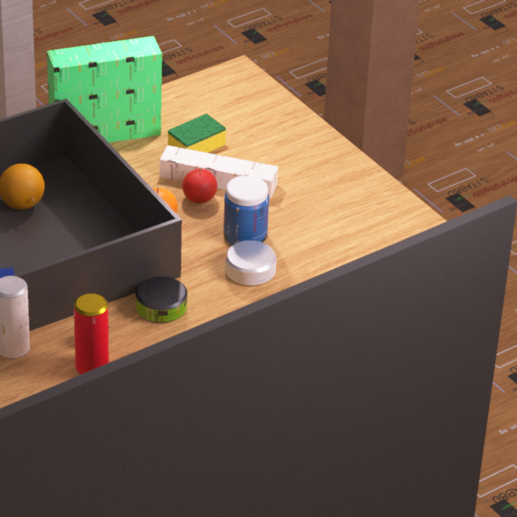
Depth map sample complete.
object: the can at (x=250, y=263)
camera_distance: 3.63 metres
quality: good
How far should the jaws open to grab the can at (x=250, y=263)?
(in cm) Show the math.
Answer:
Distance from the camera ≈ 363.0 cm (as stated)
Edges: (225, 262), (275, 262)
Span in pixels = 275 − 225 = 50 px
Focal length ≈ 2200 px
Actual span = distance from the camera × span in pixels / focal length = 363.0 × 50 / 2200 = 8.2 cm
